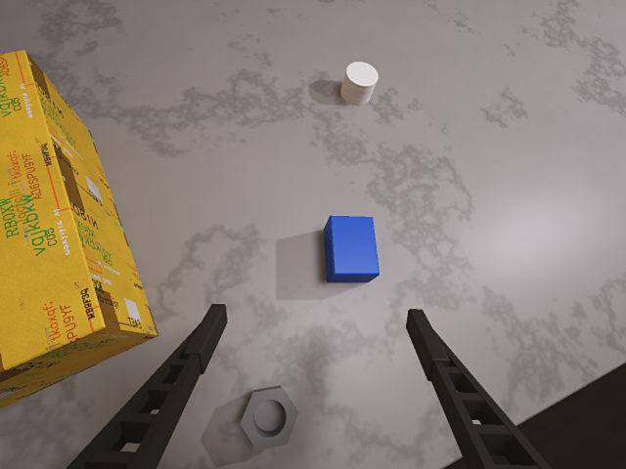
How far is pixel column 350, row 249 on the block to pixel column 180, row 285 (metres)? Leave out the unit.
0.132

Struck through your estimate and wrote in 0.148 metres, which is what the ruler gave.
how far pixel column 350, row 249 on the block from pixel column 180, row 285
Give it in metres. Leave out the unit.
0.148

